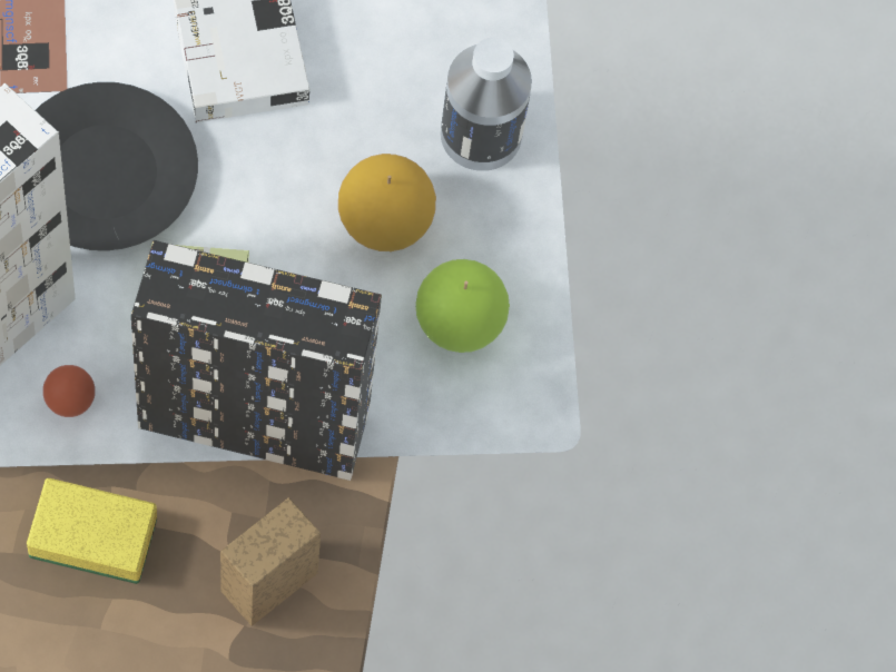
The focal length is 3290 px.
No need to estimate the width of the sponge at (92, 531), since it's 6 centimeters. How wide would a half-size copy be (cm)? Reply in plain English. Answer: That would be 3 cm.
